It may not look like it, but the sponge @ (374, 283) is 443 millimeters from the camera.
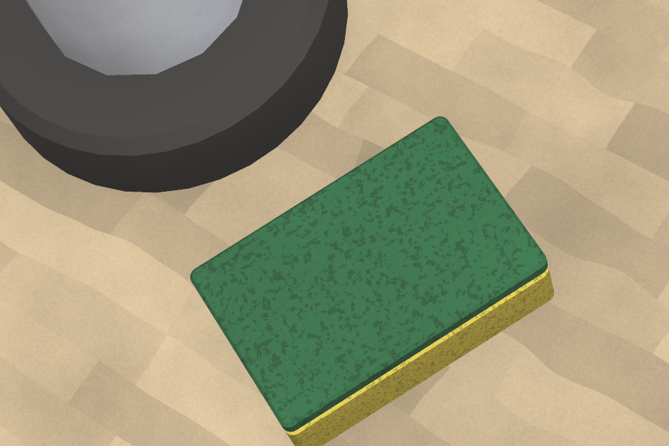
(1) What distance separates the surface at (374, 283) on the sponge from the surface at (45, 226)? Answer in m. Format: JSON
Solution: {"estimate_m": 0.088}
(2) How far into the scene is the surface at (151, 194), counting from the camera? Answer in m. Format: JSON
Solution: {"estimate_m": 0.485}
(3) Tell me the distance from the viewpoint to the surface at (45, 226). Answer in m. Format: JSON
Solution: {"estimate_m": 0.487}
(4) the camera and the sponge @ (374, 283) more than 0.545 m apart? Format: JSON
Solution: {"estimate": false}
